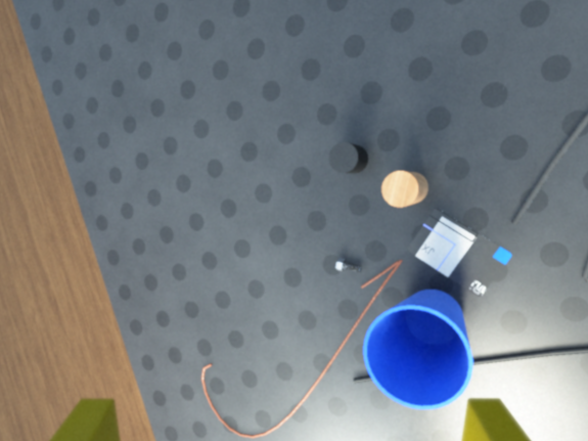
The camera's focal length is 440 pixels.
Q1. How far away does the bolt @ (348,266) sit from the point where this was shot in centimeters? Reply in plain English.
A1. Relative to the camera, the bolt @ (348,266) sits at a depth of 48.5 cm.

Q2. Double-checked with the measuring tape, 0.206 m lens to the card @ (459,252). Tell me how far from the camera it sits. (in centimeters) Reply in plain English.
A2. The scene depth at the card @ (459,252) is 20.6 cm.

